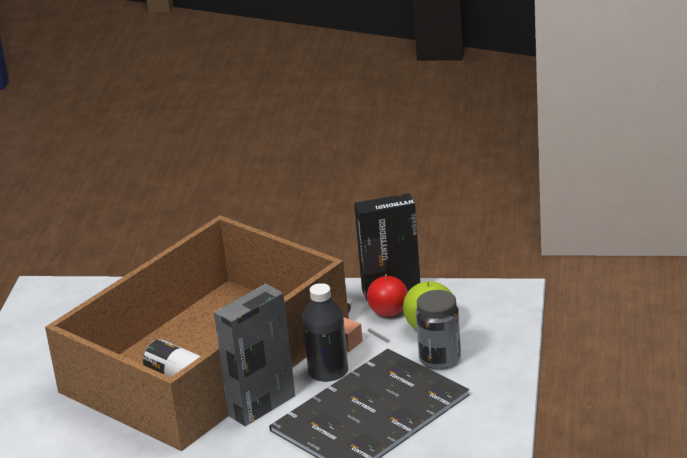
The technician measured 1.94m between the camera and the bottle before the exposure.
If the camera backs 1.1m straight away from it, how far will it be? 3.04m
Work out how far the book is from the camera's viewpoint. 1.91m
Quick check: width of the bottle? 0.04m
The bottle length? 0.12m
